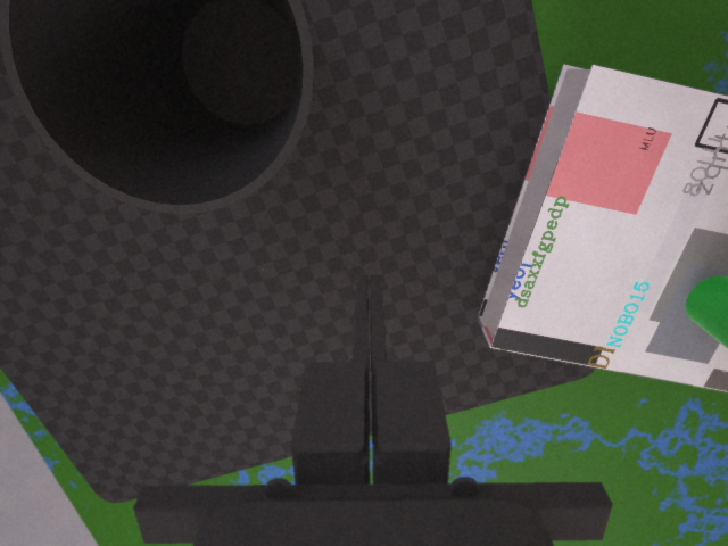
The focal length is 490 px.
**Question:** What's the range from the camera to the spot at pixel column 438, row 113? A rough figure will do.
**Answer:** The spot at pixel column 438, row 113 has a depth from the camera of 24 cm.

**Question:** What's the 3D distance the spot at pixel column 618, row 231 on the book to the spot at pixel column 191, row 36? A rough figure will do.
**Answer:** From the spot at pixel column 618, row 231 on the book to the spot at pixel column 191, row 36 it is 22 cm.

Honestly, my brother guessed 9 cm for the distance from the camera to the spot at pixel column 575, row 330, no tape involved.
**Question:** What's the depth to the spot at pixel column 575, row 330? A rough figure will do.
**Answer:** The range from the camera to the spot at pixel column 575, row 330 is 25 cm.

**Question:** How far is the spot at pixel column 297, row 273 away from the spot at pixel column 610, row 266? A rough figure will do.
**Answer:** The 3D distance between the spot at pixel column 297, row 273 and the spot at pixel column 610, row 266 comes to 16 cm.

